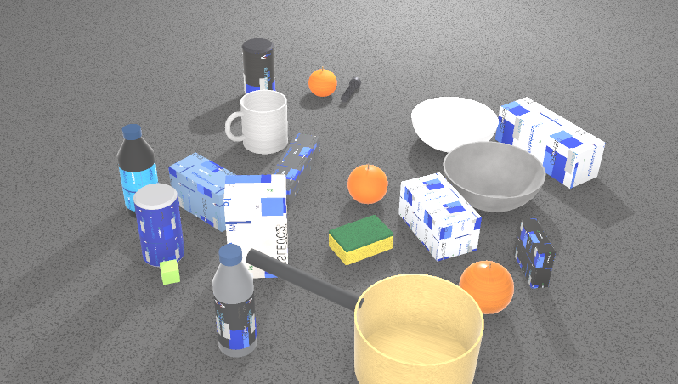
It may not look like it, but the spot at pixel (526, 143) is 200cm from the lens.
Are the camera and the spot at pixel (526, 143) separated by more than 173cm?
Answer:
yep
